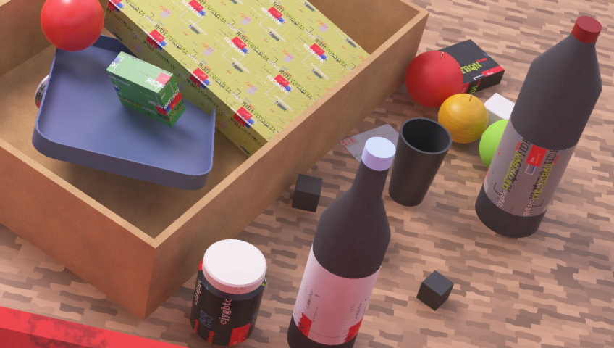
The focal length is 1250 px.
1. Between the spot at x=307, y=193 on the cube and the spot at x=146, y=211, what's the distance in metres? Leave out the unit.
0.2
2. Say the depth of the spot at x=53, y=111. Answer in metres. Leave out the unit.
1.5
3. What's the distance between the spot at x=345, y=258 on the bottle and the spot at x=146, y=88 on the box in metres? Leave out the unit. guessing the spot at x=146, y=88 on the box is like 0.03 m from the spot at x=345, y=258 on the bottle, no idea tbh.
0.36
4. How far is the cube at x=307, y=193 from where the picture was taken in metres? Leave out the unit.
1.55
